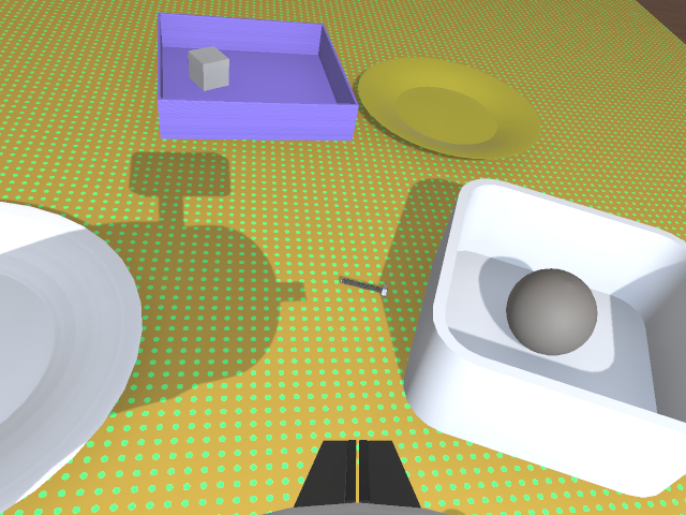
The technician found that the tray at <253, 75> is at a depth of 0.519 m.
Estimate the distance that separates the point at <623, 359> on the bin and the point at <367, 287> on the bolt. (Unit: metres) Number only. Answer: 0.166
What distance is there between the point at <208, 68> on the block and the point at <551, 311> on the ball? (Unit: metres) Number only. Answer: 0.338
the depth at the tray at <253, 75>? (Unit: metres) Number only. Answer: 0.519
